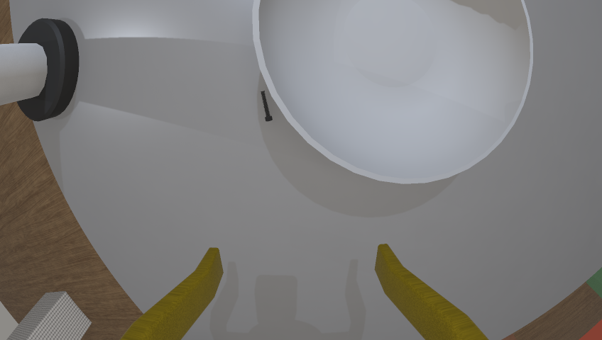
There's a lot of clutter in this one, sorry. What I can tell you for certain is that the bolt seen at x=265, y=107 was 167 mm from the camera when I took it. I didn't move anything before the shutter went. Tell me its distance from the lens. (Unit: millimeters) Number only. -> 167
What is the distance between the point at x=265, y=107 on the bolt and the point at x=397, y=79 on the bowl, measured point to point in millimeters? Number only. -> 87
